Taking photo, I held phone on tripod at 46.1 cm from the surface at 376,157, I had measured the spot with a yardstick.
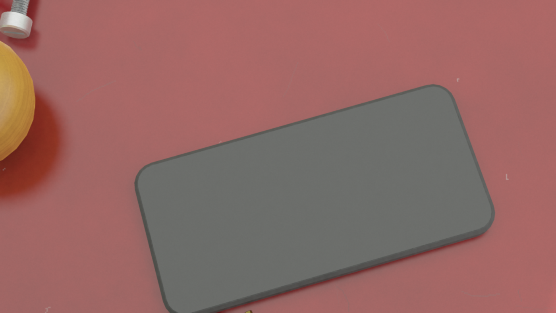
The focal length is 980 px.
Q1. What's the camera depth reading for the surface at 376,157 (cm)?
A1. 46.1

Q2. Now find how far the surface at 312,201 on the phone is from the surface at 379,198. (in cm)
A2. 3.1

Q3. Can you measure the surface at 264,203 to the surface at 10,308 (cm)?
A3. 12.7

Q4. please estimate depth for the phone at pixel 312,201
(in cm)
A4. 45.6

